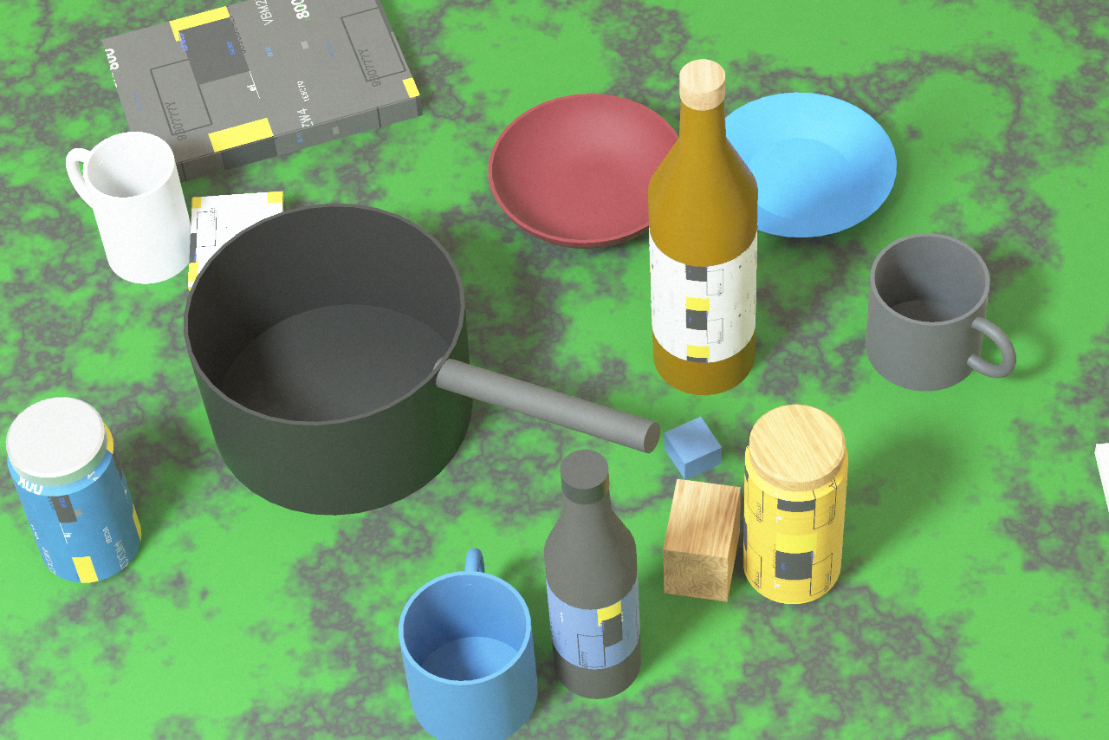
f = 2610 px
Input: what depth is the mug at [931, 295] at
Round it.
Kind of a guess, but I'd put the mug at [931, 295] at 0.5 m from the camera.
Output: roughly 2 m
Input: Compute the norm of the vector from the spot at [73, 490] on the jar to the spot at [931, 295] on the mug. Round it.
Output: roughly 0.7 m
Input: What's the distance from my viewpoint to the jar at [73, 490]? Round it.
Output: roughly 1.8 m
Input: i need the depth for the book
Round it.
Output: roughly 2.1 m
